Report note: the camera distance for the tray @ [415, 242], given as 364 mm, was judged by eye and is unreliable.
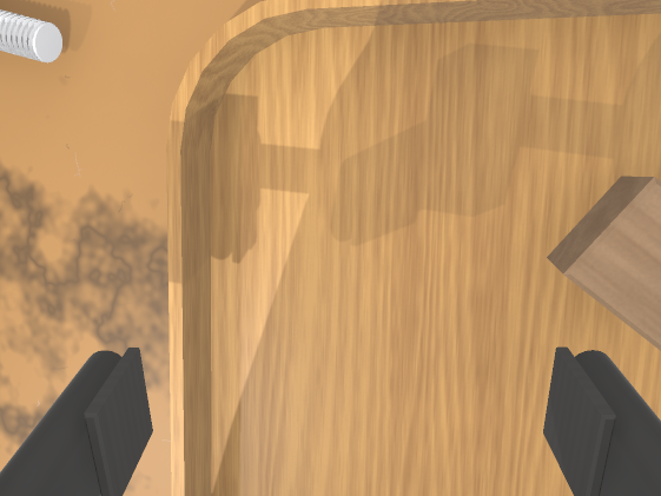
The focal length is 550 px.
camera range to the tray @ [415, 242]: 149 mm
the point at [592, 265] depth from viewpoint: 115 mm
